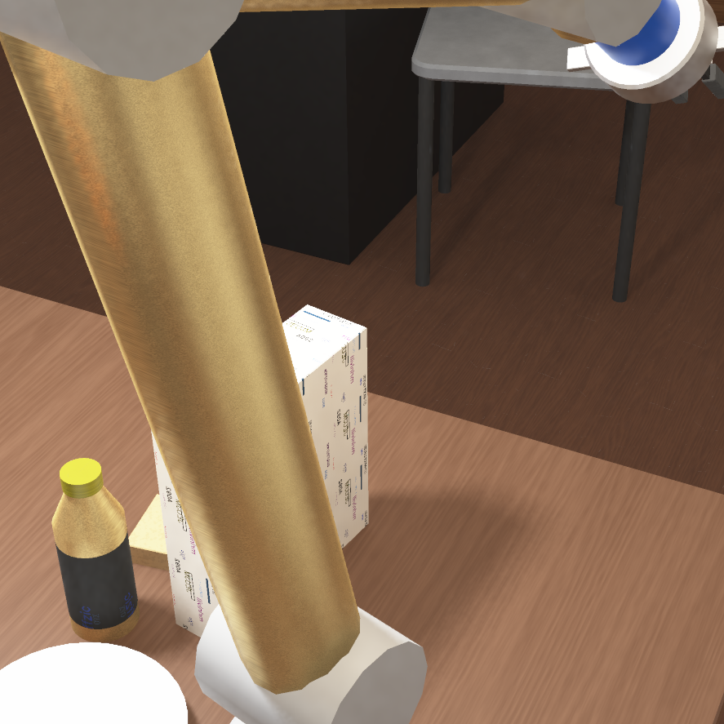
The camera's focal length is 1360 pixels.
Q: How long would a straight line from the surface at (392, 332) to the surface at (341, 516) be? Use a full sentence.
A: Measured in 3D, the distance from the surface at (392, 332) to the surface at (341, 516) is 56 inches.
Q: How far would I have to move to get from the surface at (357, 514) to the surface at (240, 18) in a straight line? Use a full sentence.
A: A string stretched from the surface at (357, 514) to the surface at (240, 18) would measure 63 inches.
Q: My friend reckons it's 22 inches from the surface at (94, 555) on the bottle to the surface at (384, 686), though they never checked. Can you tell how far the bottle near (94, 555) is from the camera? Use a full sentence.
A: The camera is separated from the bottle near (94, 555) by 39 inches.
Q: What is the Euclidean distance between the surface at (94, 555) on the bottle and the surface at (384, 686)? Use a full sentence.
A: From the surface at (94, 555) on the bottle to the surface at (384, 686) it is 11 inches.
